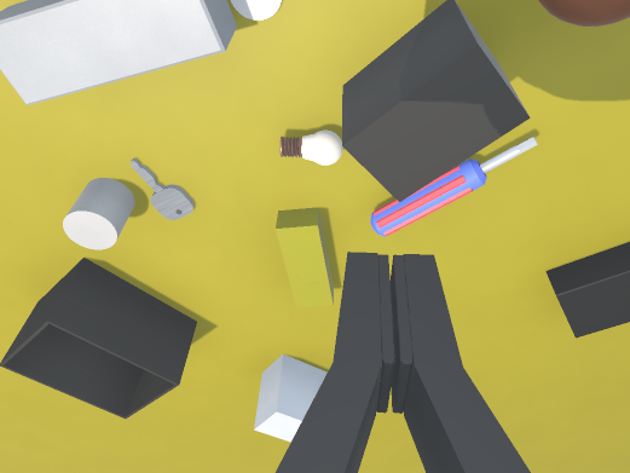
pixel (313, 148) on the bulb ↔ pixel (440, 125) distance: 0.082 m
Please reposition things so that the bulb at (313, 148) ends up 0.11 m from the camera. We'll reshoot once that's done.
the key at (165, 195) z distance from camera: 0.311 m
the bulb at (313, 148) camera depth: 0.268 m
